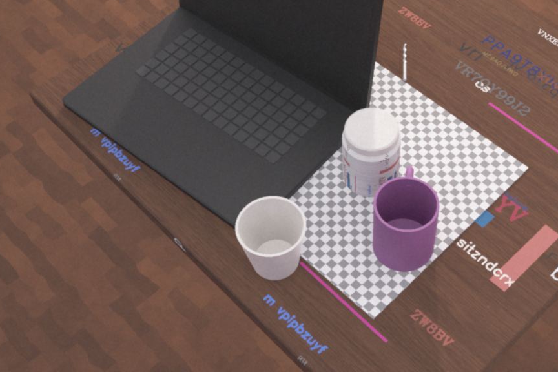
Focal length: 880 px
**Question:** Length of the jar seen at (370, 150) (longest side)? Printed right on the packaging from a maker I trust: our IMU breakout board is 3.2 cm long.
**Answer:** I make the jar seen at (370, 150) about 11.6 cm.

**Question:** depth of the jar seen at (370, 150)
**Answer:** 104.9 cm or so.

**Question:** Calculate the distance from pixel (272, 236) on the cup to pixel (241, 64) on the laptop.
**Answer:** About 29 cm, straight-line.

